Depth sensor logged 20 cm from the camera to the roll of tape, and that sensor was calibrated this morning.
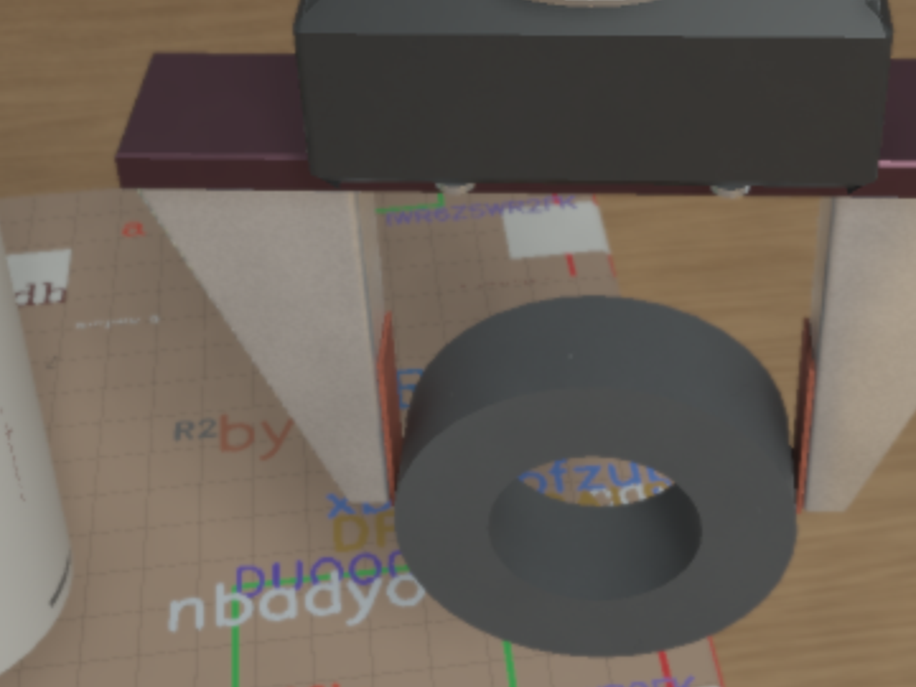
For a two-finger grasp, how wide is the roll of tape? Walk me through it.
Distance from the camera = 20.0 cm (from the question)
Edges: (400, 477), (792, 477)
Apparent size = 792 - 400 = 392 px
Focal length ≈ 1860 px
Real size = distance from the camera × apparent size / focal length = 20.0 × 392 / 1860 = 4.2 cm
